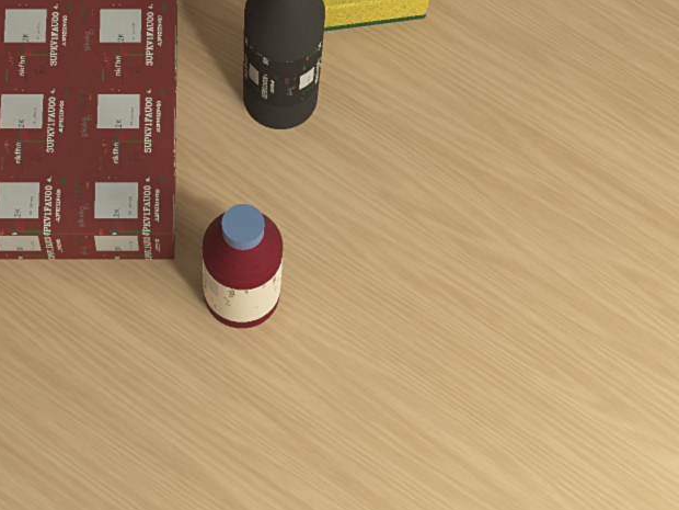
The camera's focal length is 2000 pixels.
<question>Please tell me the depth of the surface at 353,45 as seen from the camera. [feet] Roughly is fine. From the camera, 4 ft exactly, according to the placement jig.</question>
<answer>4 ft</answer>
